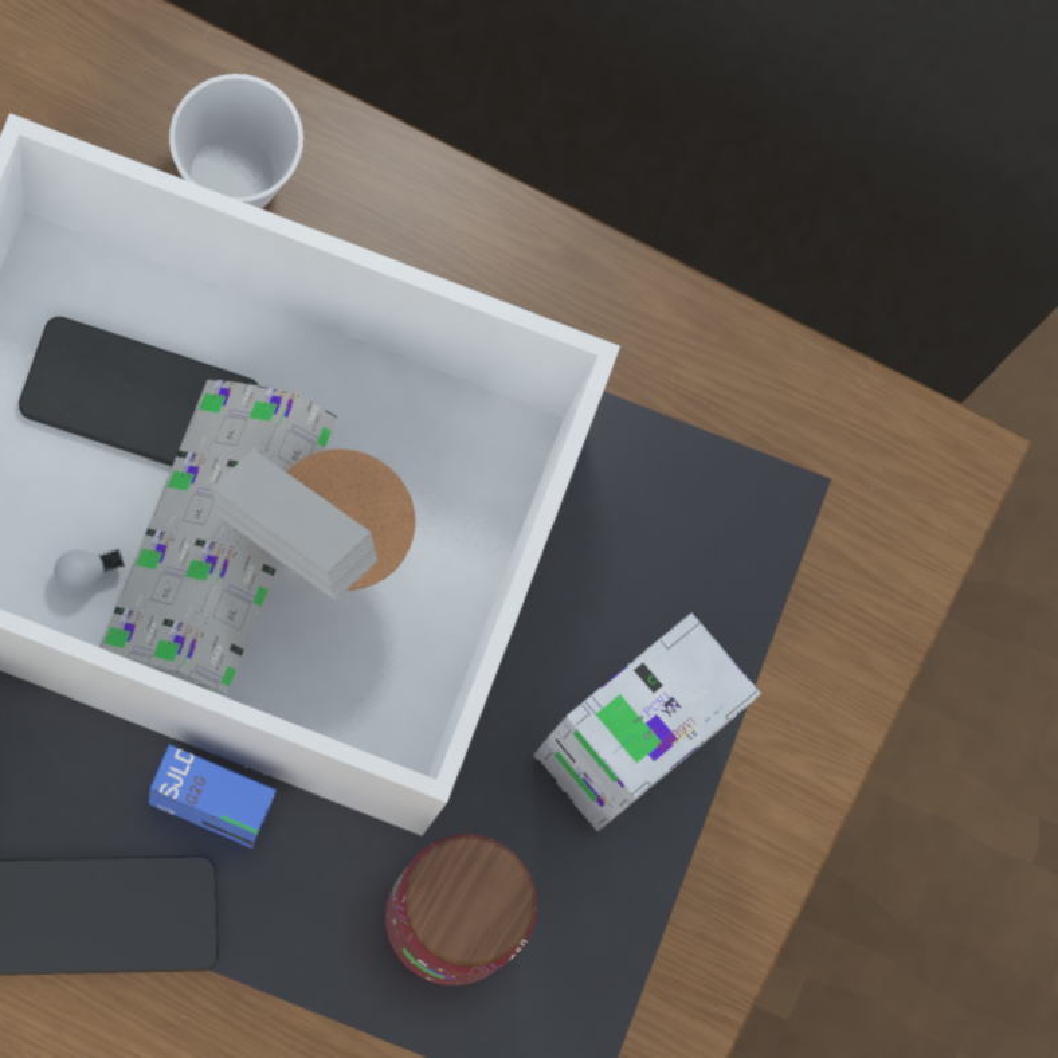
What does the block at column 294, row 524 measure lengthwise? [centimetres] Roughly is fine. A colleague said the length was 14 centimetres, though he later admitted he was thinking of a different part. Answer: Somewhere around 11 centimetres.
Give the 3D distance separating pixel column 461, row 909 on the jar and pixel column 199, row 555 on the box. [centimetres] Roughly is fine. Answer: ~28 centimetres
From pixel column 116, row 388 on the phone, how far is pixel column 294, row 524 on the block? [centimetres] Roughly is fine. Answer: Somewhere around 22 centimetres.
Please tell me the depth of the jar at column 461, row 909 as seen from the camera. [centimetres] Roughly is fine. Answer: Its depth is about 221 centimetres.
